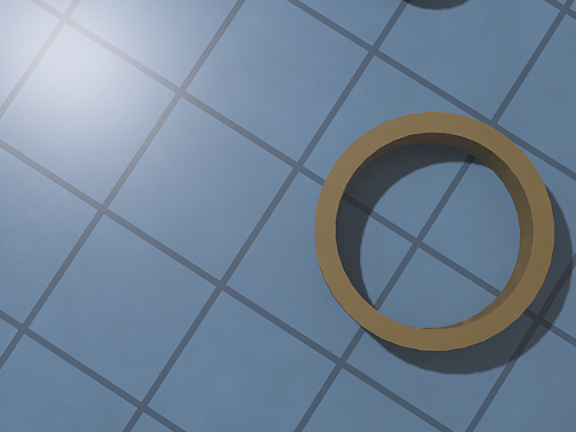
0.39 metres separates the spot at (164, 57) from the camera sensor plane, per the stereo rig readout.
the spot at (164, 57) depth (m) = 0.39
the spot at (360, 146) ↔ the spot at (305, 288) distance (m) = 0.064
